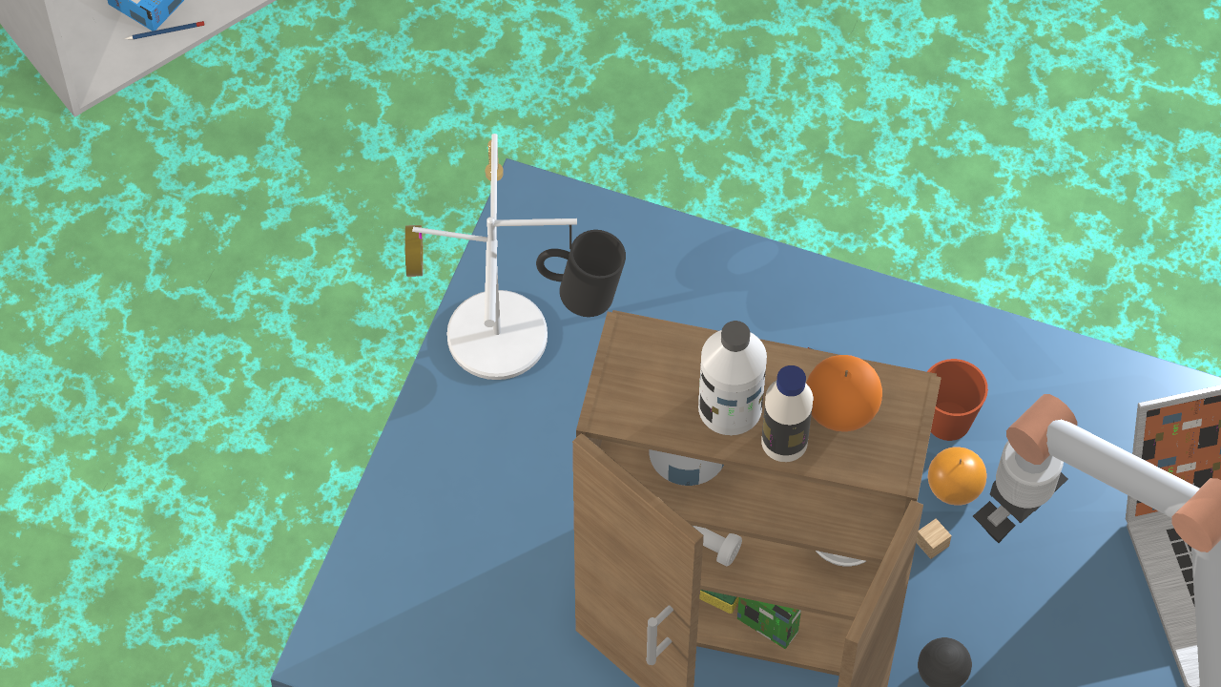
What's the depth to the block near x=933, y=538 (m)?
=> roughly 3.79 metres
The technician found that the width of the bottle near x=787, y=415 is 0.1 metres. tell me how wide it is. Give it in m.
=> 0.1 metres
